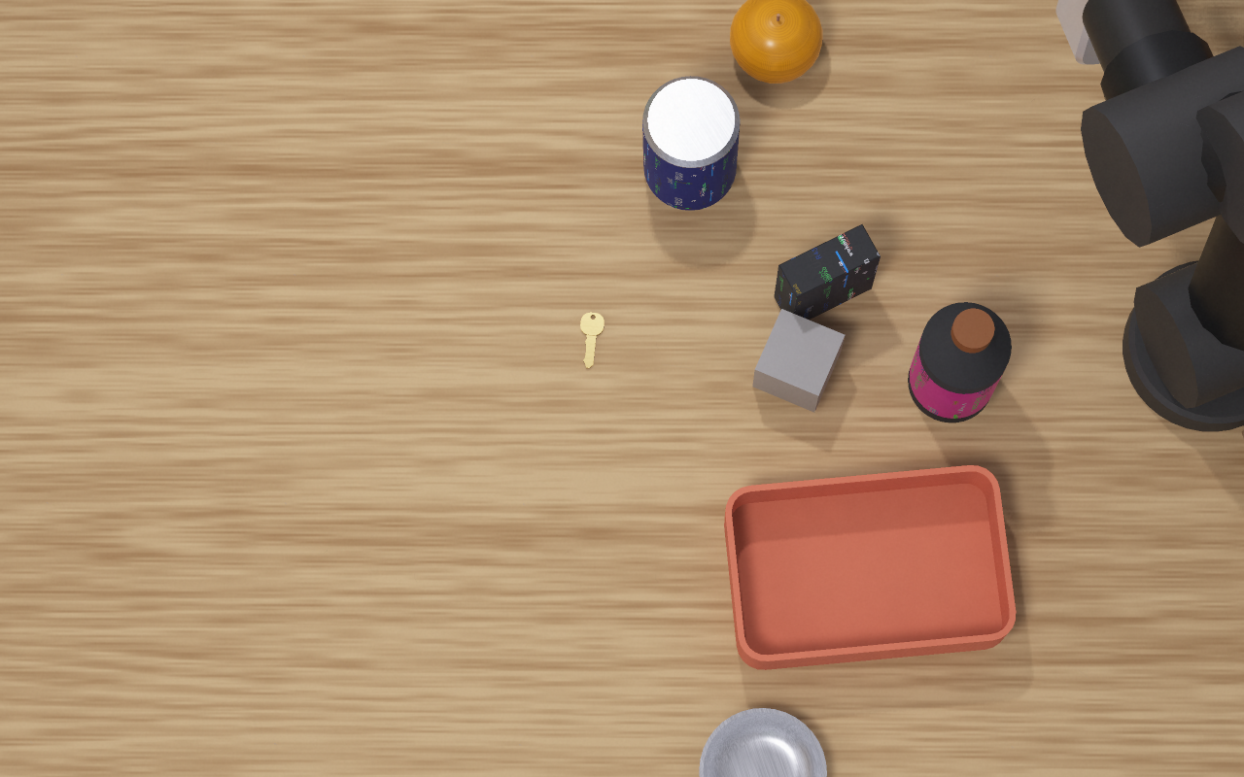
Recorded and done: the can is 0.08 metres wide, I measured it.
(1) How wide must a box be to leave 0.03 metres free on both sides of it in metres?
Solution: 0.14 metres
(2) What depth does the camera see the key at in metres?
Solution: 2.2 metres
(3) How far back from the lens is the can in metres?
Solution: 2.11 metres
